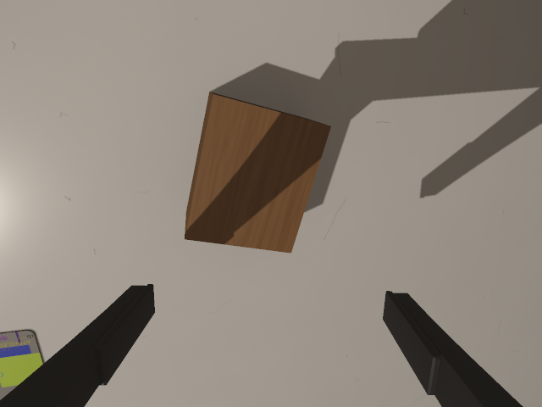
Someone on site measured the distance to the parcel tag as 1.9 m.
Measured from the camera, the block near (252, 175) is 0.121 m away.
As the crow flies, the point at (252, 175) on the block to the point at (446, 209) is 0.13 m.
